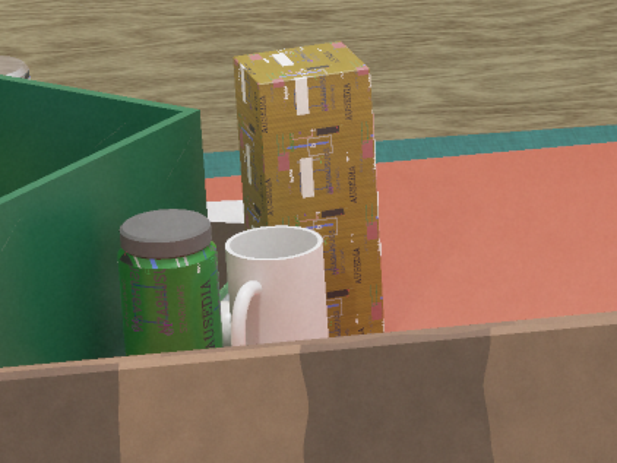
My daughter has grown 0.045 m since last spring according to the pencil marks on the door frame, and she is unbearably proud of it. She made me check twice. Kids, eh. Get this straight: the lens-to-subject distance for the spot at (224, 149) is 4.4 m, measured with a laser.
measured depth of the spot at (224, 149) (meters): 4.4
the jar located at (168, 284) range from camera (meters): 2.09
